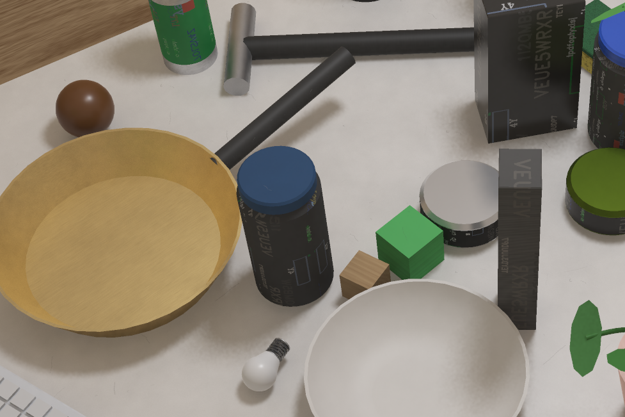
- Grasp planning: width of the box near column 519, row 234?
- 0.033 metres
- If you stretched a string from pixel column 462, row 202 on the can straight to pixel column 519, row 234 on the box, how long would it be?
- 0.165 metres
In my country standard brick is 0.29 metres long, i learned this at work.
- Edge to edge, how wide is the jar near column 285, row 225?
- 0.071 metres
